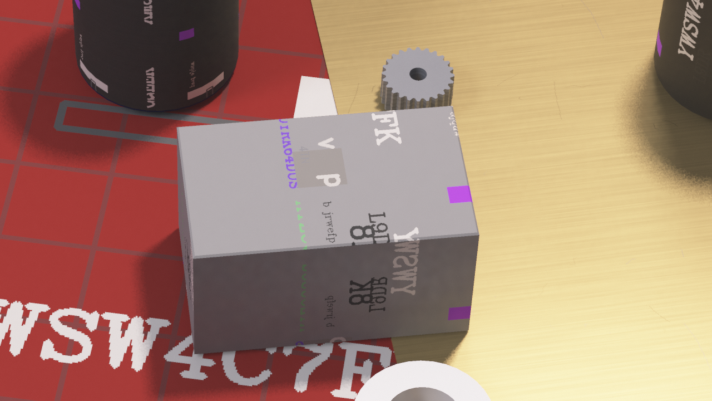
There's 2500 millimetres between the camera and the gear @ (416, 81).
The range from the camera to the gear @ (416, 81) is 2500 millimetres.
